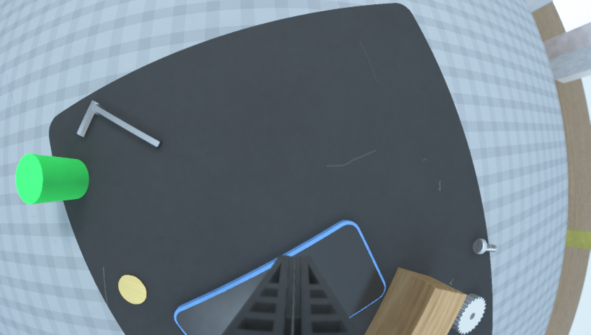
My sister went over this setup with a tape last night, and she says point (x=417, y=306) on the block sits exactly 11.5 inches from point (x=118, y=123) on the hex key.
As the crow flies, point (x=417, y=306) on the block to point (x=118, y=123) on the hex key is 11.5 inches.
